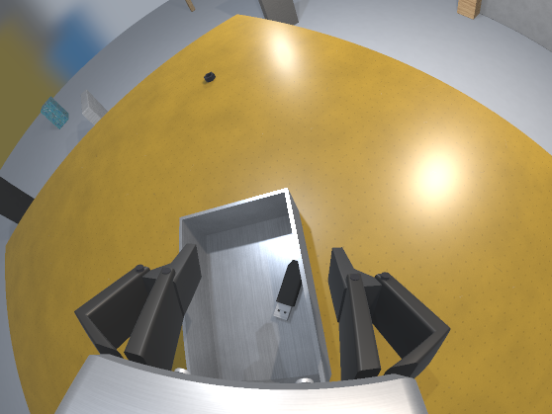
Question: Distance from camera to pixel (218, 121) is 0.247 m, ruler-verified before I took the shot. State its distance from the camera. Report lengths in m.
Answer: 0.247

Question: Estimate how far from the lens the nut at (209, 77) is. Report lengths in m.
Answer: 0.279

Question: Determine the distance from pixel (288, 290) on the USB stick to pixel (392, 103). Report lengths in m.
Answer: 0.178

